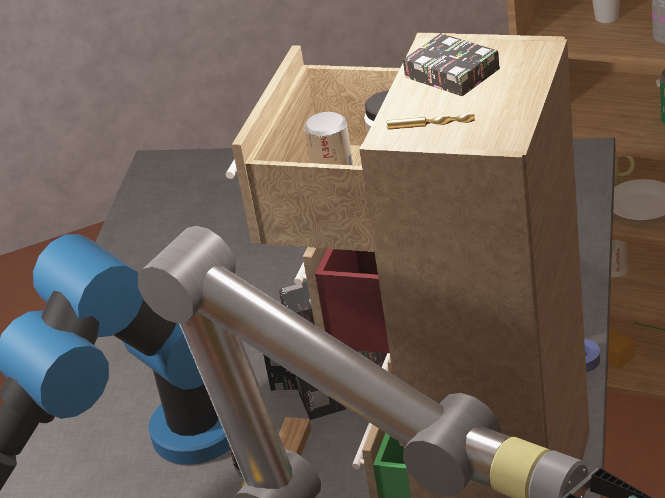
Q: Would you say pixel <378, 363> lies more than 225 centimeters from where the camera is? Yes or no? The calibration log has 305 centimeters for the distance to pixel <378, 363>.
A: Yes
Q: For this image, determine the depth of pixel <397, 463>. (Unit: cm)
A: 271 centimeters
